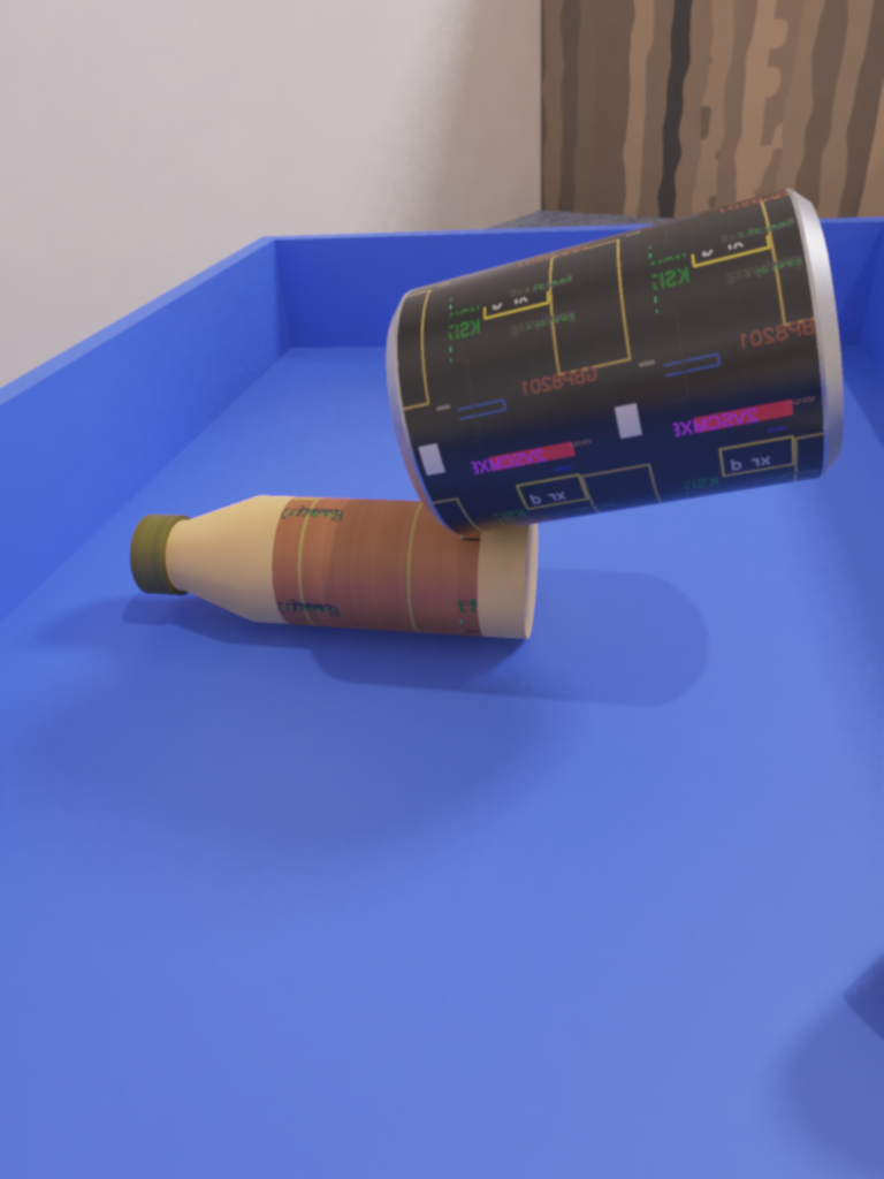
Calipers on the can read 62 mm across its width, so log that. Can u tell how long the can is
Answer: 95 mm.
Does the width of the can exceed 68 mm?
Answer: No.
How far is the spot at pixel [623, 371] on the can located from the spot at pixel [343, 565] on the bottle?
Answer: I get 101 mm.
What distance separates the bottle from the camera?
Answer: Depth: 243 mm.
